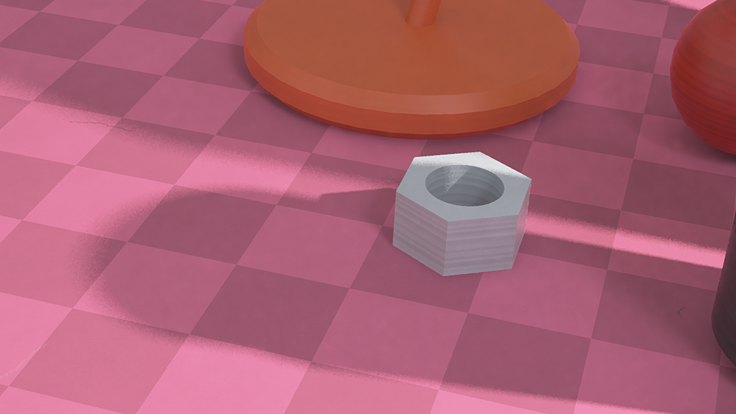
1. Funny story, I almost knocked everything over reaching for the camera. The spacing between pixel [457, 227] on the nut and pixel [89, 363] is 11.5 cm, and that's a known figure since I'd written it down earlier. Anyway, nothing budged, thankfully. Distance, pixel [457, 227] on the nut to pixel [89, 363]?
It comes to 11.5 cm.
